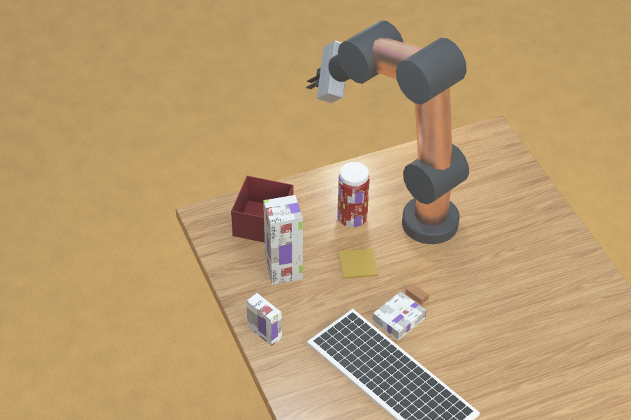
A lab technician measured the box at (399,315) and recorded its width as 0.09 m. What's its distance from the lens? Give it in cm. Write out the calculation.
Actual span ≈ 9.0 cm (from the question)
Endpoints: (383, 329), (415, 302)
Span in pixels = √((415 − 383)² + (329 − 302)²) = 42 px
Focal length ≈ 1260 px
Depth = focal length × actual span ÷ span in pixels = 1260 × 9.0 ÷ 42 = 270.0 cm
